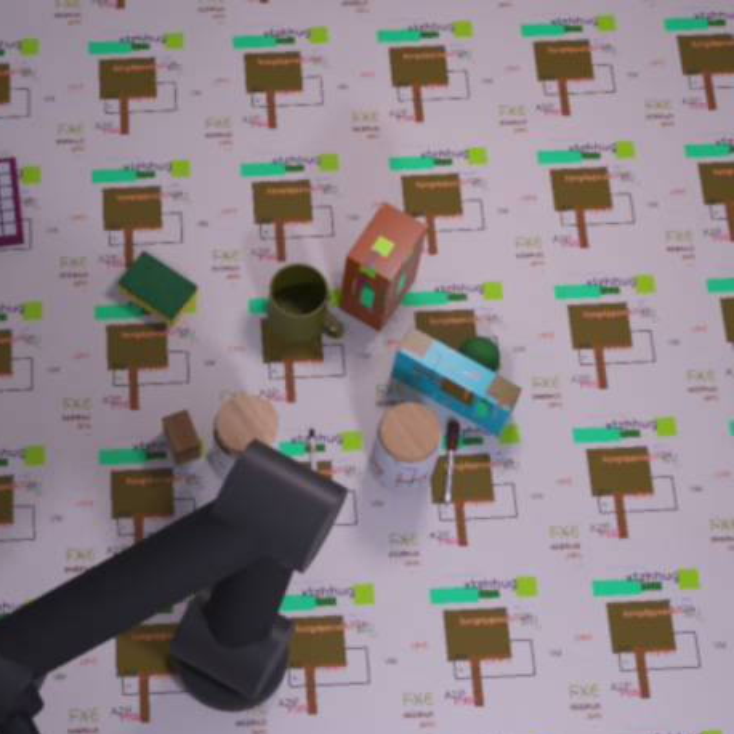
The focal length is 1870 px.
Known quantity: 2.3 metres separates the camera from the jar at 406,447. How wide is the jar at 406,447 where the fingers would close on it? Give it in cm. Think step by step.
Distance from the camera = 230.0 cm, as given
Opposite edges: (375, 438), (436, 457)
Apparent span = √((436 - 375)² + (457 - 438)²) = 64 px
Physical span = distance from the camera · apparent span / focal length = 230.0 · 64 / 1870 = 7.9 cm
